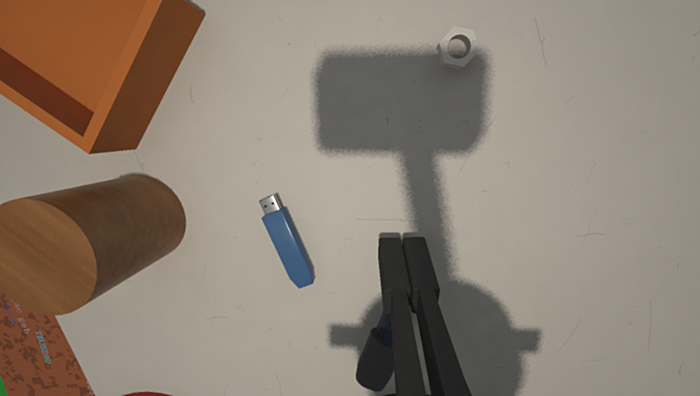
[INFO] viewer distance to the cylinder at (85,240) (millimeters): 105
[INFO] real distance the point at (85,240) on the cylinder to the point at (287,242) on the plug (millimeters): 70
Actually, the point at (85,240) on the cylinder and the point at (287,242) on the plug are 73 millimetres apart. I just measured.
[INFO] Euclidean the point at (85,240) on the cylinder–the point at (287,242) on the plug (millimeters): 73
